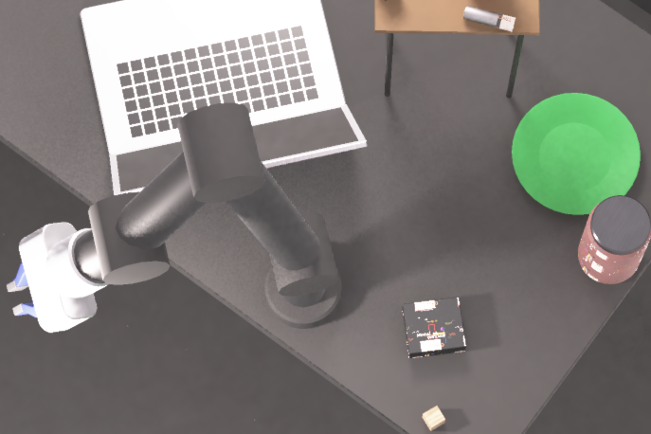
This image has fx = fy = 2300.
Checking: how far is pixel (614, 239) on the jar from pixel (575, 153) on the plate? About 0.22m.
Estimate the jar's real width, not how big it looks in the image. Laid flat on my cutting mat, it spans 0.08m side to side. From what you told me, 0.08m.
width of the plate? 0.17m
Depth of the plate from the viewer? Depth: 3.03m.
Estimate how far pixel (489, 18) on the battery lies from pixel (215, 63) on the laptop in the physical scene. It comes to 0.43m.
